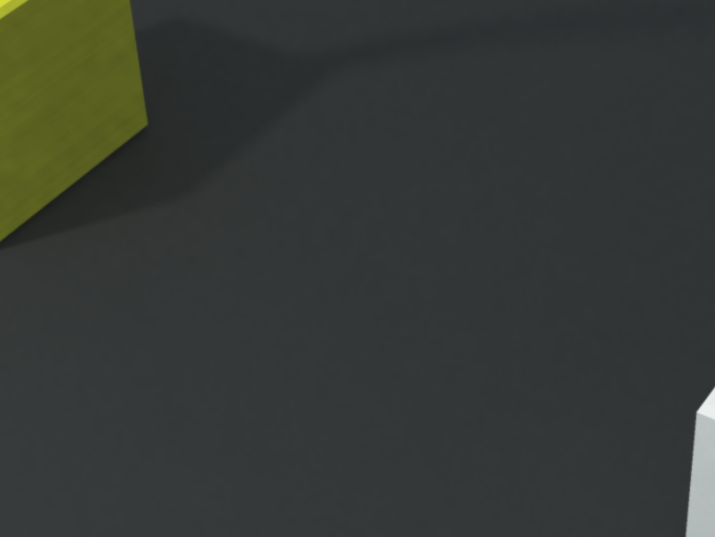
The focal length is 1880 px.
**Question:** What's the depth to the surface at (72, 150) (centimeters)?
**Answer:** 63.1 cm.

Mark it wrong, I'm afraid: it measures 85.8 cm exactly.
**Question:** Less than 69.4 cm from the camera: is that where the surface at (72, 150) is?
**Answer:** No.

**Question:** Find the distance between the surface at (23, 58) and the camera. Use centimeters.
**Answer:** 80.8 cm.

